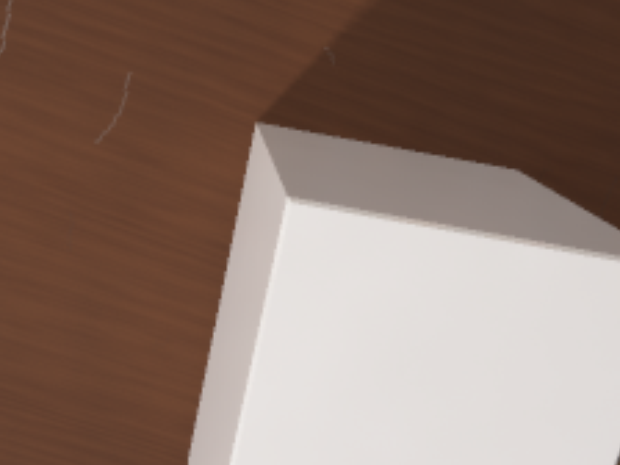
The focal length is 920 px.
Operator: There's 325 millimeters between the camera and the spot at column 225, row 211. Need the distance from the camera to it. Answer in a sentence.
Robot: The distance from the camera to the spot at column 225, row 211 is 325 millimeters.
